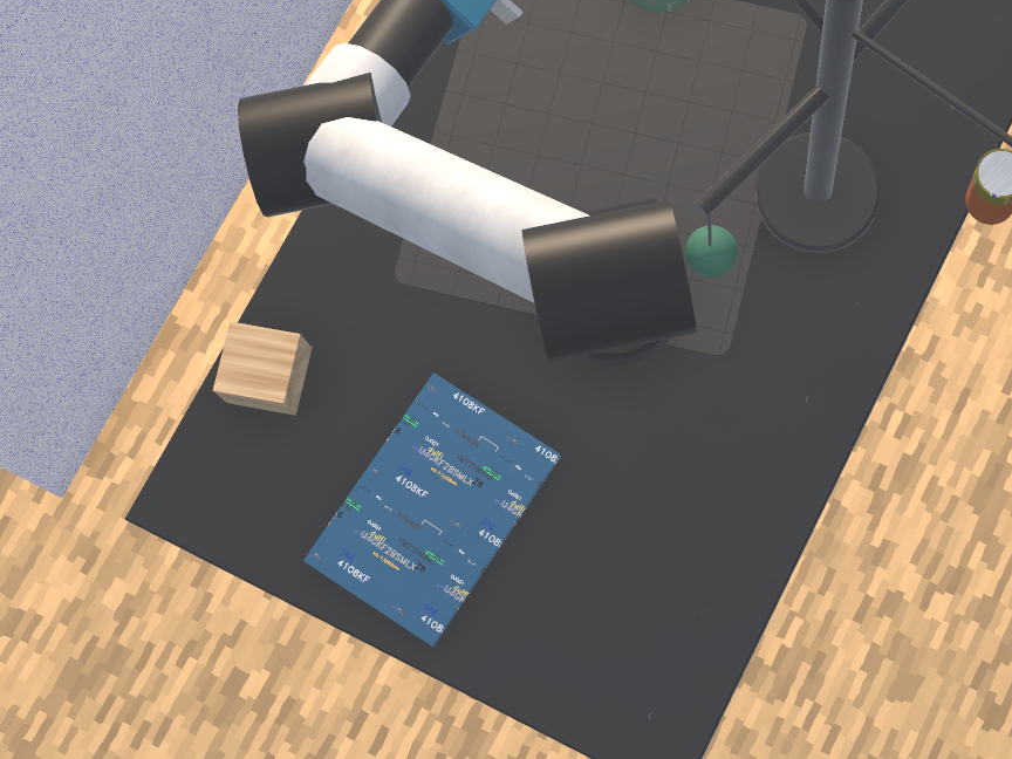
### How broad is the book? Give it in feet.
The span of the book from edge to edge is 0.4 feet.

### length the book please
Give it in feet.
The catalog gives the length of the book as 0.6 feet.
The span of the book along its longest direction is 0.6 feet.

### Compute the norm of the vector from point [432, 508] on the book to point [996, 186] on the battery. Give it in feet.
Point [432, 508] on the book and point [996, 186] on the battery are 2 feet apart.

